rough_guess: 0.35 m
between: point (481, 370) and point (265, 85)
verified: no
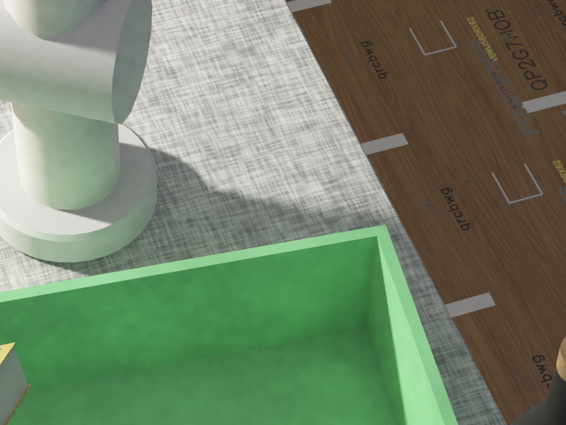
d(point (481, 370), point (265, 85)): 0.98 m
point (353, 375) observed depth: 1.54 m
